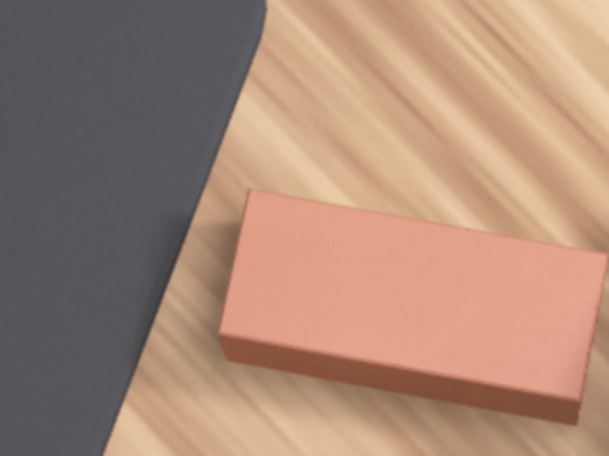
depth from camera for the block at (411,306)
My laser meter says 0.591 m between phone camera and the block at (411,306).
0.591 m.
